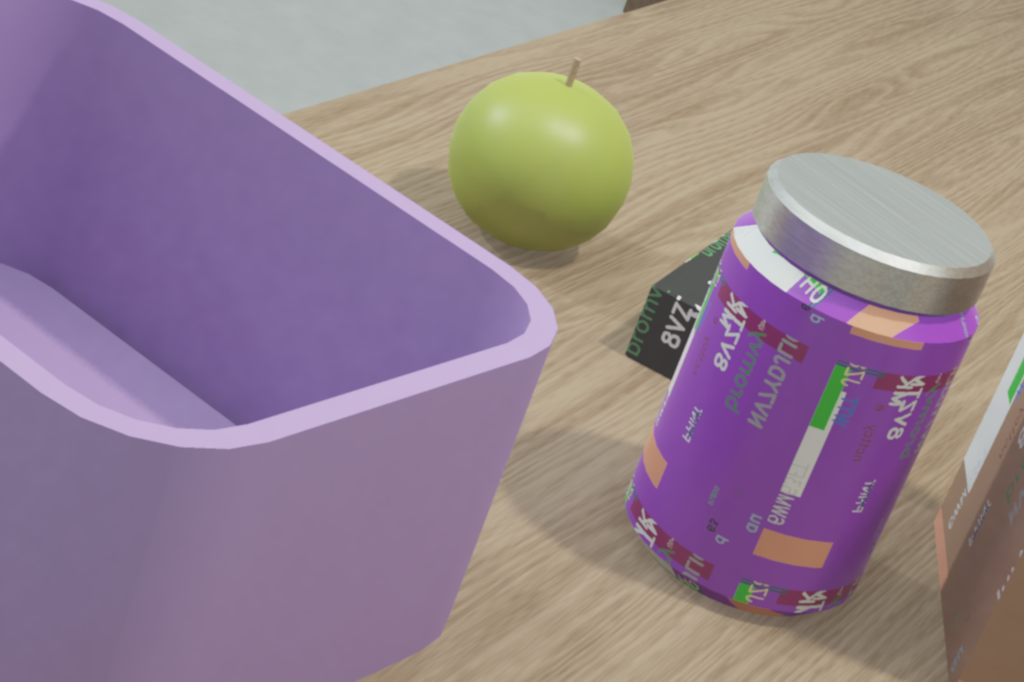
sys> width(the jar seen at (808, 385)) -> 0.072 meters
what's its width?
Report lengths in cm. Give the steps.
Real span ~ 7.2 cm (your figure)
There's nothing to calculate: the width is 7.2 cm.
